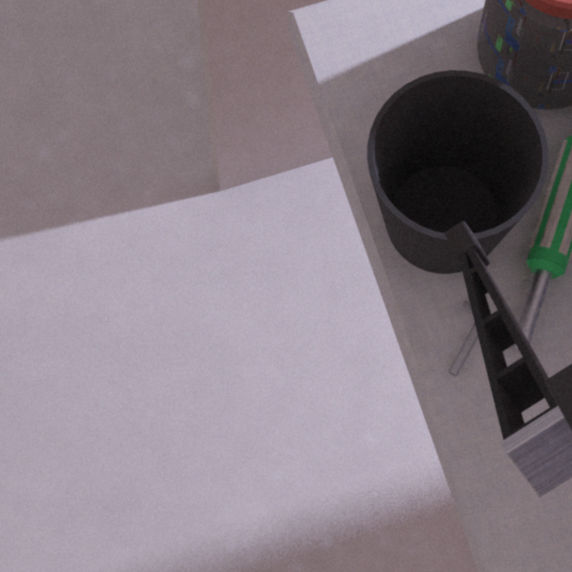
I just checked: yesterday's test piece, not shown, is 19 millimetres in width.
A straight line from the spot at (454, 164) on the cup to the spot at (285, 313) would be 736 millimetres long.
